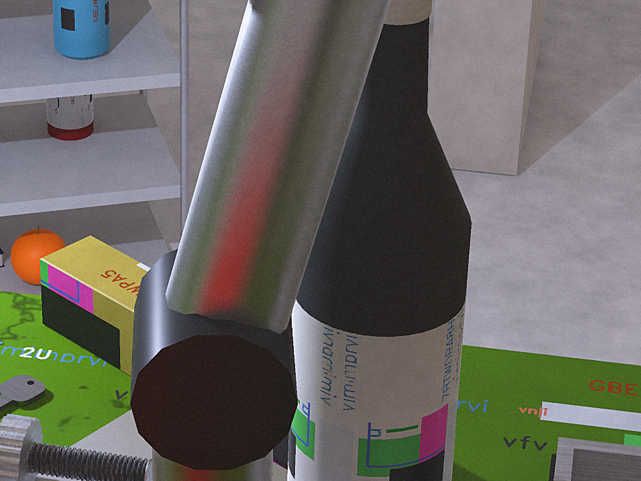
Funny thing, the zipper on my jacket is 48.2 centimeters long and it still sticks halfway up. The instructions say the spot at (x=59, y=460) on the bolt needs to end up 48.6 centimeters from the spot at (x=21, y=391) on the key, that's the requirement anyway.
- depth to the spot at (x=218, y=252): 74.9 centimeters.
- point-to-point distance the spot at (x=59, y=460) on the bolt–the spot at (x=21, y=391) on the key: 9.6 centimeters.
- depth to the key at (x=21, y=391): 109.9 centimeters.
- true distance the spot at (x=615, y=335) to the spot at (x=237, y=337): 171.6 centimeters.
